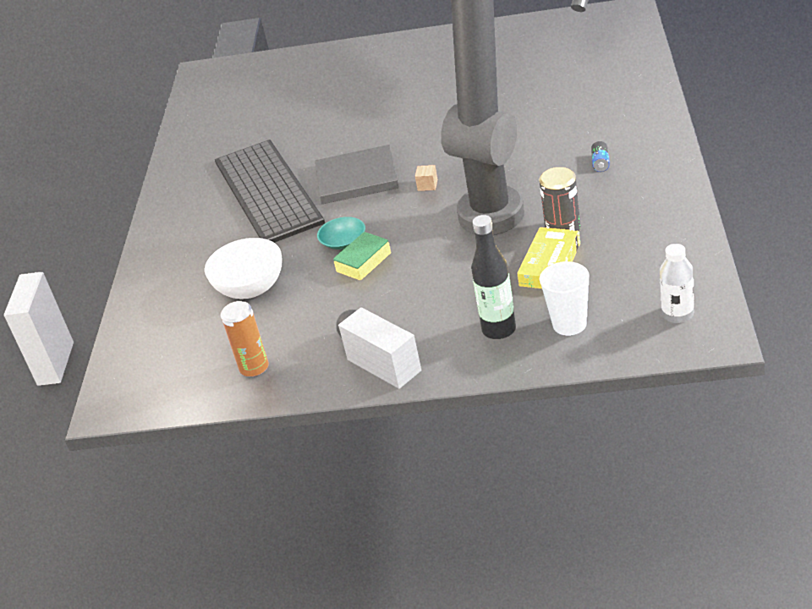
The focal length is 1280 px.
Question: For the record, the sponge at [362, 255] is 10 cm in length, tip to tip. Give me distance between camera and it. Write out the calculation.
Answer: Real span = 10.0 cm (given)
Edge pixels: (342, 273), (381, 238)
Apparent span = sqrt((381 - 342)^2 + (273 - 238)^2) = 52 px
Distance from the camera = focal length * real span / apparent span = 1280 * 10.0 / 52 = 246.2 cm
